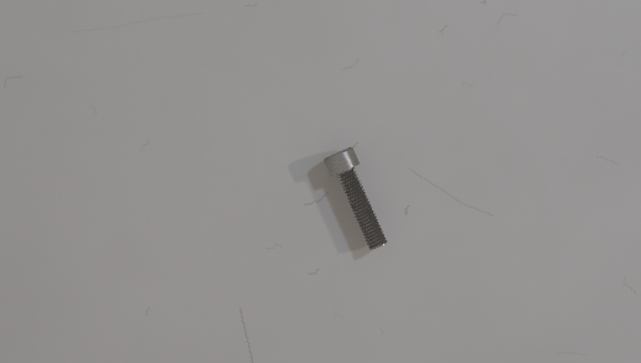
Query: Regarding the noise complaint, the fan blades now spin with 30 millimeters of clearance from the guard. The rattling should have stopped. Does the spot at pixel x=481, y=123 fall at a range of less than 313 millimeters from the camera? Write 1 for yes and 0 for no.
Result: 1
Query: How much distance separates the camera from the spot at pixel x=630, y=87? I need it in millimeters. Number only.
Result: 202
